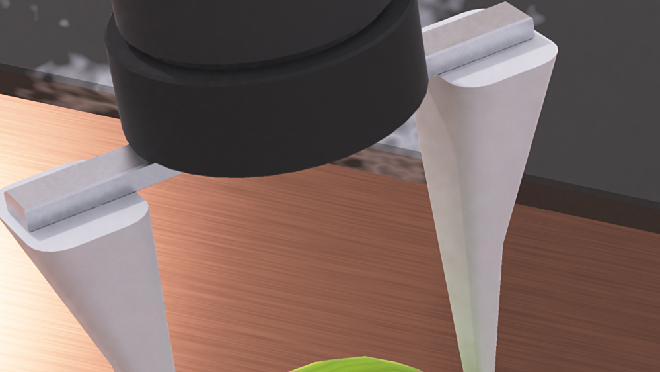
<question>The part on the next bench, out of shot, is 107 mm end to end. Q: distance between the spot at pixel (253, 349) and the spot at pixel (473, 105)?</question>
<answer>1020 mm.</answer>
